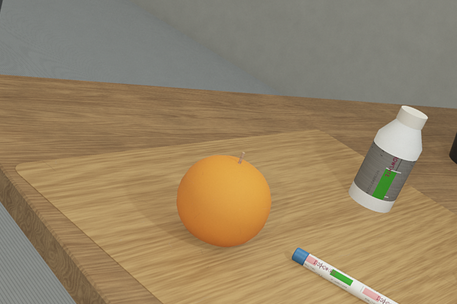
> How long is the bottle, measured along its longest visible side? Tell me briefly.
Approximately 11.8 cm.
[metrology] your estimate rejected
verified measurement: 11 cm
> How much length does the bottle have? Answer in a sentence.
I'll go with the given 11 cm.
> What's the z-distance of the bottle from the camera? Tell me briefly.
74.6 cm.
